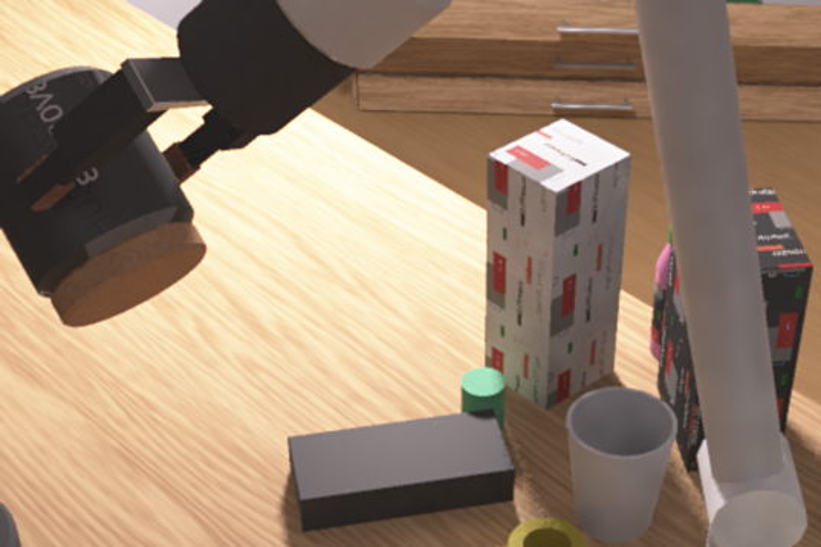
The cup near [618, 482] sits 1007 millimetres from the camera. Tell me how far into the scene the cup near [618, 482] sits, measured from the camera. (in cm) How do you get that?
Distance from the camera = 100.7 cm, as given
So the depth is 100.7 cm.
